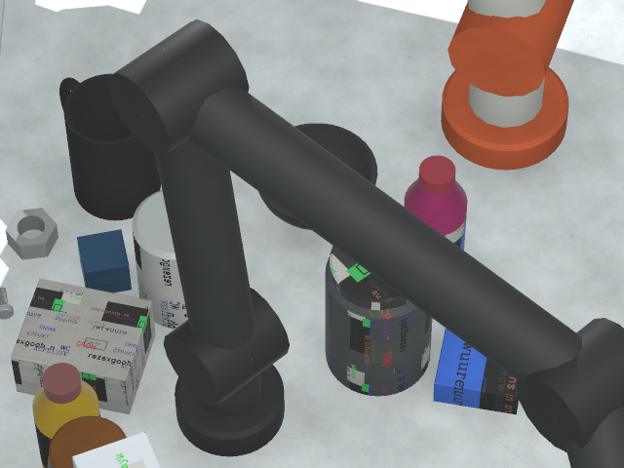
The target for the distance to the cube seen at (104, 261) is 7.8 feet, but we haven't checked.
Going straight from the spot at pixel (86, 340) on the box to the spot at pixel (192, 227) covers 0.8 feet.
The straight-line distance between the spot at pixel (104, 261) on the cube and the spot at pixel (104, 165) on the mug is 0.3 feet.
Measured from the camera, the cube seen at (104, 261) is 7.2 feet away.
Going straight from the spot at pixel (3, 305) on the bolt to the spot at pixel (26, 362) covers 0.3 feet.
